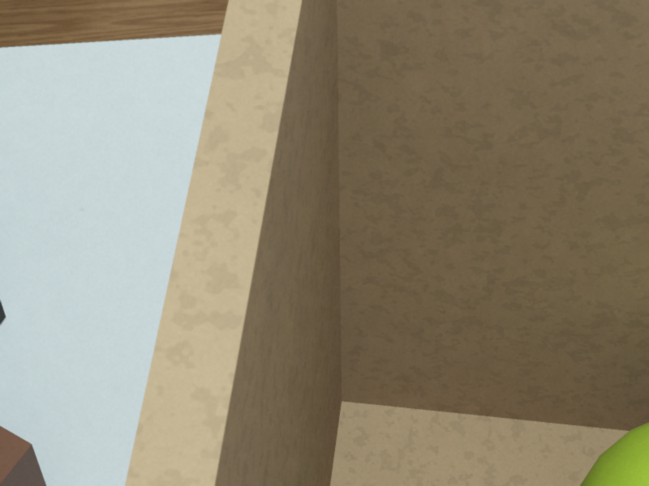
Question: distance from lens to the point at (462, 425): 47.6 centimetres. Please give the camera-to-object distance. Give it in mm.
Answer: 476 mm.

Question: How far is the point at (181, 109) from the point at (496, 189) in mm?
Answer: About 188 mm.

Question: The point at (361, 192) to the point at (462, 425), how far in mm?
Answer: About 110 mm.

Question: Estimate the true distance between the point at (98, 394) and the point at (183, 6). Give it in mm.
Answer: About 989 mm.

